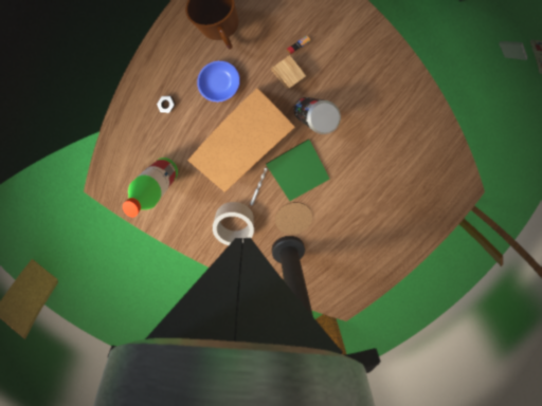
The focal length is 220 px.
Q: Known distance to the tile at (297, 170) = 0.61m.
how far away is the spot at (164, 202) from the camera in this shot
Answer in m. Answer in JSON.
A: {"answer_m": 0.64}
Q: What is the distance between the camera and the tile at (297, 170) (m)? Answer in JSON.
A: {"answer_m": 0.61}
